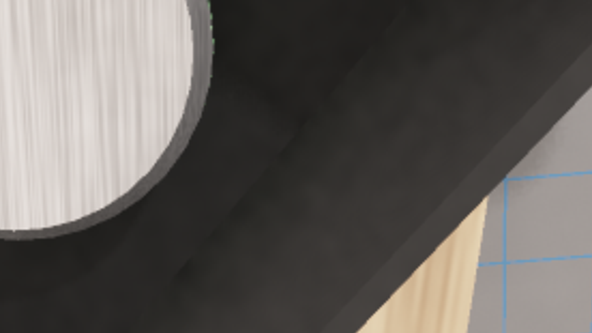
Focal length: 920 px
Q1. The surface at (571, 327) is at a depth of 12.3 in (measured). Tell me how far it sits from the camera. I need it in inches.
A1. 12.3

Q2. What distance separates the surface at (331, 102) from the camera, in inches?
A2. 10.5

